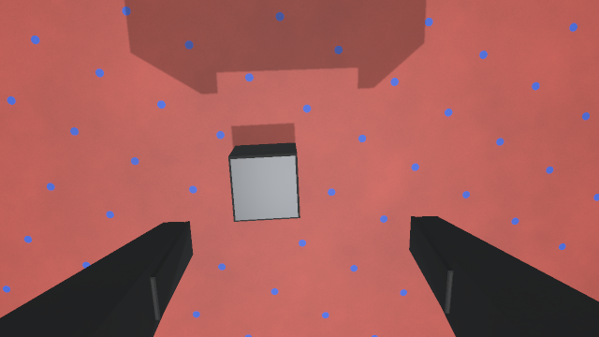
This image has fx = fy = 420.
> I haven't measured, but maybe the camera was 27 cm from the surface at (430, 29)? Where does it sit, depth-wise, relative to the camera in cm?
~22.8 cm
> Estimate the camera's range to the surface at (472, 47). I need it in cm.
~23.1 cm
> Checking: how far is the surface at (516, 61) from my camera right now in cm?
~23.4 cm
